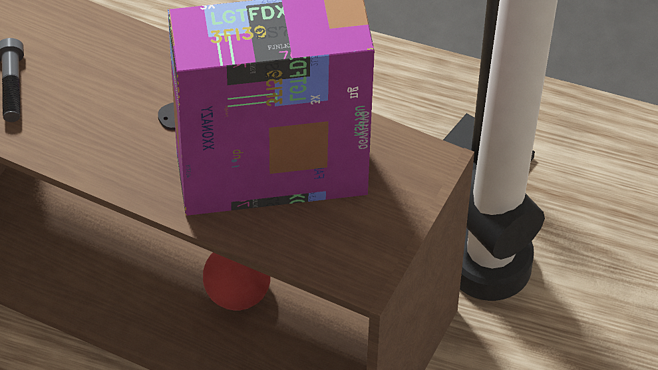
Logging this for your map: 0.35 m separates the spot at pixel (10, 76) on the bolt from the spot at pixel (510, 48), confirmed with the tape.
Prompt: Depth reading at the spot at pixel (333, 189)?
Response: 1.58 m.

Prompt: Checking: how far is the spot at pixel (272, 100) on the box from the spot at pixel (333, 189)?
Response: 0.11 m.

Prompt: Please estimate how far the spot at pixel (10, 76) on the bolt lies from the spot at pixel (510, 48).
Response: 0.35 m.

